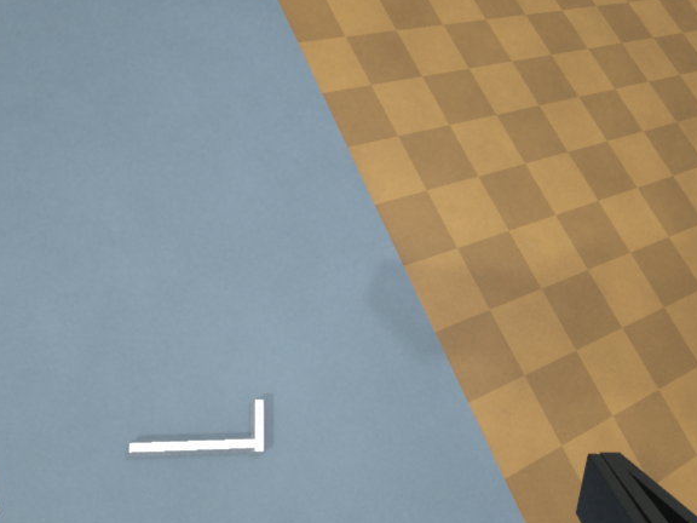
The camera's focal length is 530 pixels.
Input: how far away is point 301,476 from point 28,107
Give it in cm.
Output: 20.3 centimeters
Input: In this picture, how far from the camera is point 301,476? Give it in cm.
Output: 20.9 centimeters
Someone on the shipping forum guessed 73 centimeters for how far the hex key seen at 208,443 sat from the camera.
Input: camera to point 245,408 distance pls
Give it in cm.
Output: 21.4 centimeters
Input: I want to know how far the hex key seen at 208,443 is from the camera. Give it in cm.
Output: 20 centimeters
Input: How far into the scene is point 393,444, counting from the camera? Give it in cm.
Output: 22.5 centimeters
